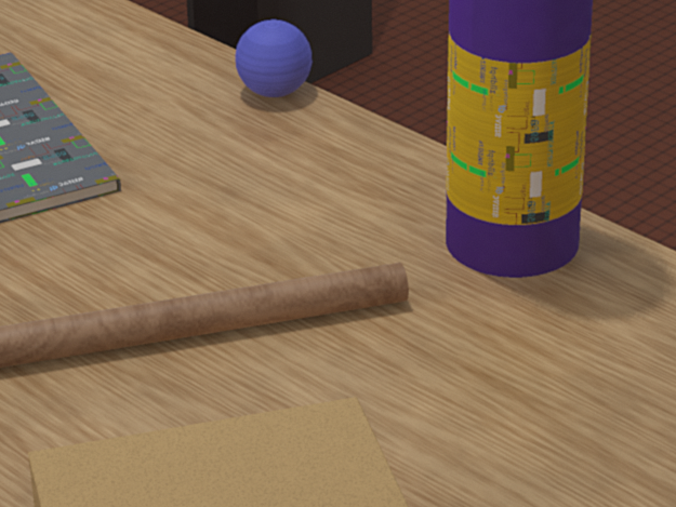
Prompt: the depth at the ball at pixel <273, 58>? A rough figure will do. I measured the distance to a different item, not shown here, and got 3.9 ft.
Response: 5 ft

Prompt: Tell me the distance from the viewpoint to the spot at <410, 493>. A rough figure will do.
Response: 4 ft

